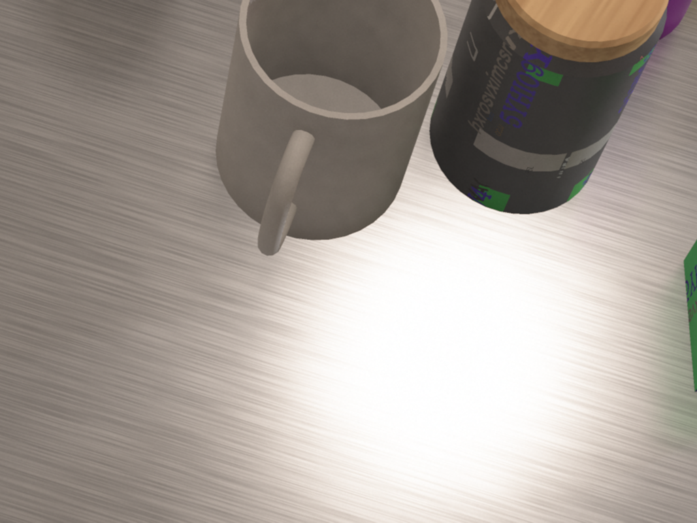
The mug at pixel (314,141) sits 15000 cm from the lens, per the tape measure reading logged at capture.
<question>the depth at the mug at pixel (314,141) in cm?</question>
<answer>15000 cm can't be right. It looks like about 94.2 cm.</answer>
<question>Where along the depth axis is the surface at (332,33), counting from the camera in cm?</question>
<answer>about 102.4 cm</answer>
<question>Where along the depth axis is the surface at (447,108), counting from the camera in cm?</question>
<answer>about 101 cm</answer>
